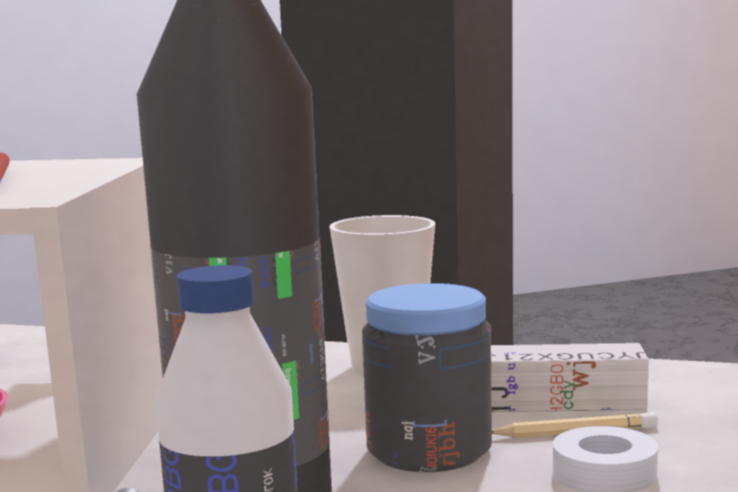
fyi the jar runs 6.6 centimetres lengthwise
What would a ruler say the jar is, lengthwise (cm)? 6.6 centimeters
